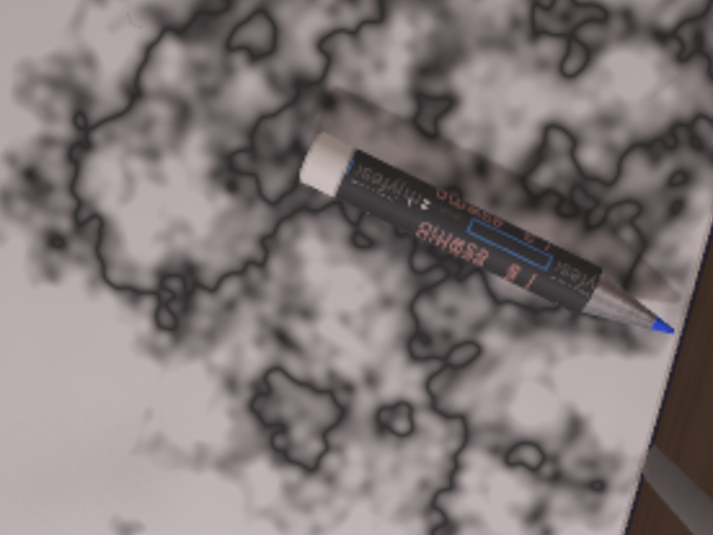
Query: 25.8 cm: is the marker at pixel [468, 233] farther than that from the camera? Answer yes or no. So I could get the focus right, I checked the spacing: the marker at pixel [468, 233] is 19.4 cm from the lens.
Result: No
